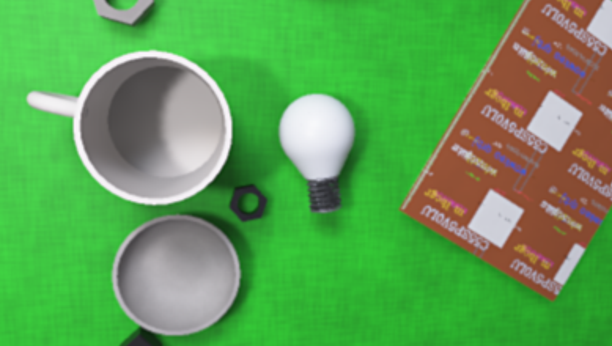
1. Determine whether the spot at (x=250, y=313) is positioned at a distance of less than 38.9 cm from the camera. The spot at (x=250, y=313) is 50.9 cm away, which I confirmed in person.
No.
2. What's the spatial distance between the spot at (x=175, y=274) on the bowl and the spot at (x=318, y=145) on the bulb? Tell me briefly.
Straight line: 15.4 cm.
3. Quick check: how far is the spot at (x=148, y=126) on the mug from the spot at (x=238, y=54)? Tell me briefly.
Straight line: 8.6 cm.
